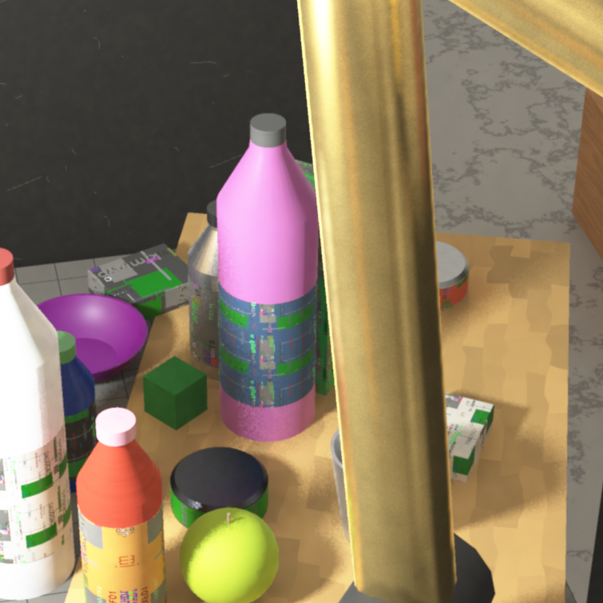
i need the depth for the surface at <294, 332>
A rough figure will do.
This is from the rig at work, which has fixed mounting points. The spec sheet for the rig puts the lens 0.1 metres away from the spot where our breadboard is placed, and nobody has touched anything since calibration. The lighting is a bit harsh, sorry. I'd say 1.7 metres.
